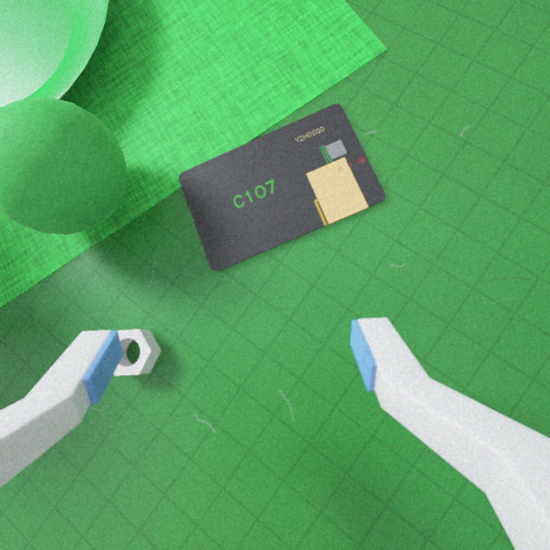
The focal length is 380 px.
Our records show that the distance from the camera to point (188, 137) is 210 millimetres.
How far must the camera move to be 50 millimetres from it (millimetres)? 160 millimetres
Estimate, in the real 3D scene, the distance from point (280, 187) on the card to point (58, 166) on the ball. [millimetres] 100 millimetres
